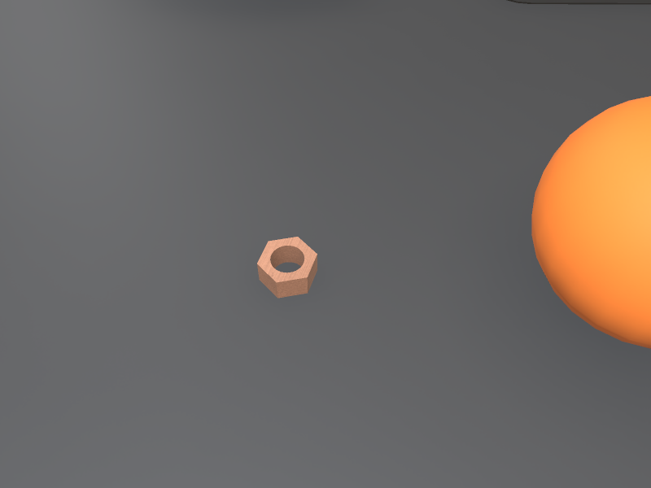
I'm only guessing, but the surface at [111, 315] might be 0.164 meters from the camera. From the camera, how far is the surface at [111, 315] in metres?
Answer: around 0.217 meters
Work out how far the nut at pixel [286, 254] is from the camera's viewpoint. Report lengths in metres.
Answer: around 0.229 meters
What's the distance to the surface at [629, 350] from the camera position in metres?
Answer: around 0.209 meters
